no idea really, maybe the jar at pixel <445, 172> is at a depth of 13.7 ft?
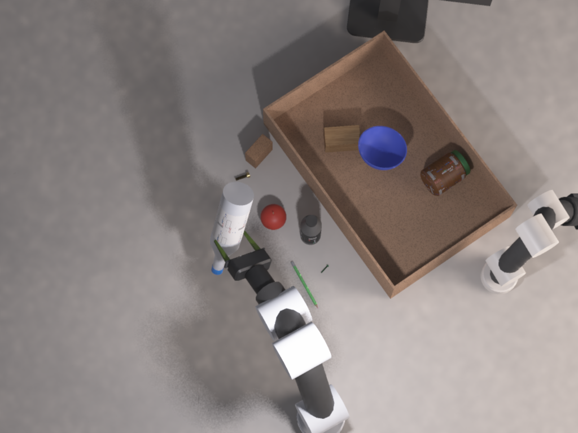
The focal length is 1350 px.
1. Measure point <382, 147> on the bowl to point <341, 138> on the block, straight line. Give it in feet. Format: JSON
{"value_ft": 0.4}
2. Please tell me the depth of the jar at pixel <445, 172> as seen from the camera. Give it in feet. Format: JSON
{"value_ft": 11.8}
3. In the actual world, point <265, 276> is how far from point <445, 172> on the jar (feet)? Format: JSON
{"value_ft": 2.1}
